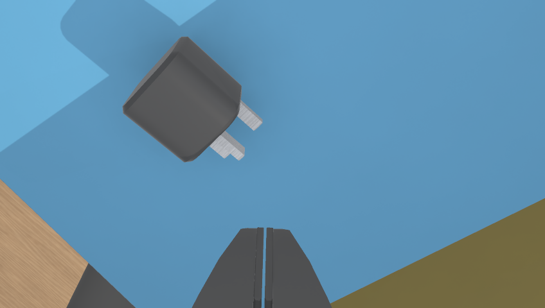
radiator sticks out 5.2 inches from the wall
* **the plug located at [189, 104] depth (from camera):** 8.2 inches
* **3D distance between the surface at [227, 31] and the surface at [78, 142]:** 4 inches
